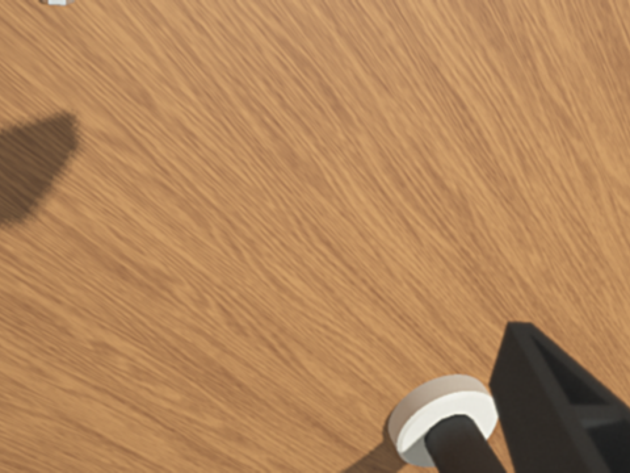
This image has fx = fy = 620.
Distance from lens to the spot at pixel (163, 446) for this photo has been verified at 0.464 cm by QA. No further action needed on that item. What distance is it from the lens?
It looks closer to 0.464 metres, so I'd double-check that 0.464 cm.
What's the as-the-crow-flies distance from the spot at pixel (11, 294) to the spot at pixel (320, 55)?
approximately 0.225 metres
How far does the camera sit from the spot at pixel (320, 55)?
approximately 0.336 metres
